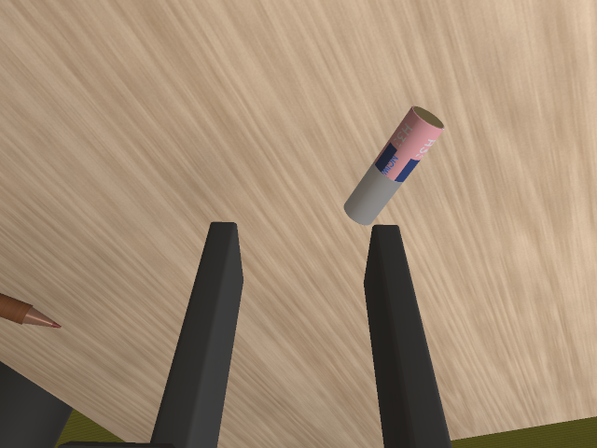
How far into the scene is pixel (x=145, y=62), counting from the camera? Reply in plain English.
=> 0.154 m from the camera.
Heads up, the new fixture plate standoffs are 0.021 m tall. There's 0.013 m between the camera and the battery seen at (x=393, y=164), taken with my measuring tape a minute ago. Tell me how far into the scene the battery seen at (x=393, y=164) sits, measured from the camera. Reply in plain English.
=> About 0.159 m, going by the photo. Is 0.013 m a typo?
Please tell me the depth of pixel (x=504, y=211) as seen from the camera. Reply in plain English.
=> It's about 0.186 m away.
